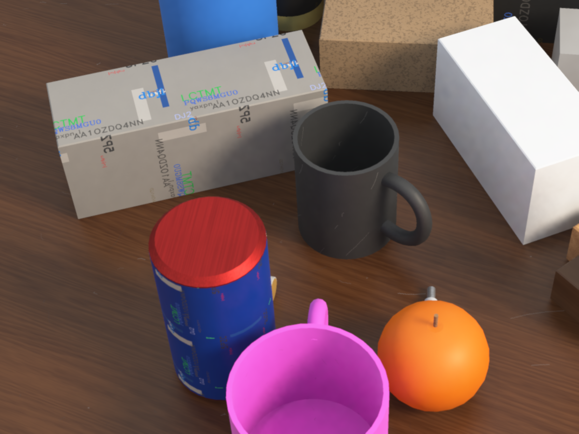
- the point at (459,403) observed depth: 66.4 centimetres
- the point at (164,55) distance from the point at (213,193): 16 centimetres
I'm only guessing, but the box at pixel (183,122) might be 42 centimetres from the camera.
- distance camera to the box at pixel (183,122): 76.2 centimetres
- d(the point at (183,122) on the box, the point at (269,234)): 9.8 centimetres
